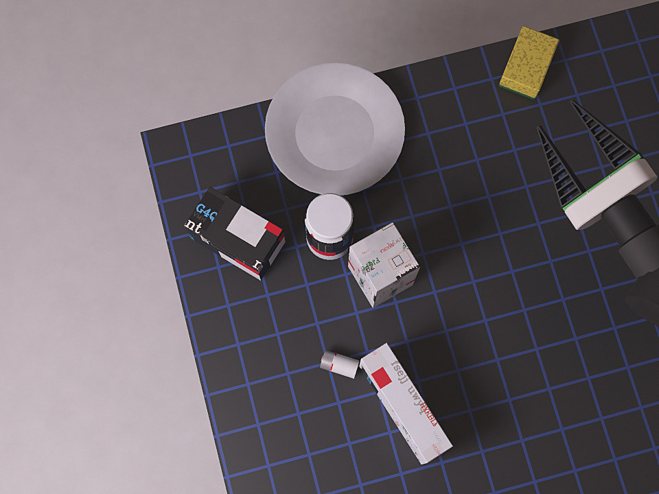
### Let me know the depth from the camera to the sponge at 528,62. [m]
1.52

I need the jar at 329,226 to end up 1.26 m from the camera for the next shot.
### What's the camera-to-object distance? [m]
1.37

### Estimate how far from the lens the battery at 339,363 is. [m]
1.43

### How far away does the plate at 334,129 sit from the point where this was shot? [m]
1.53

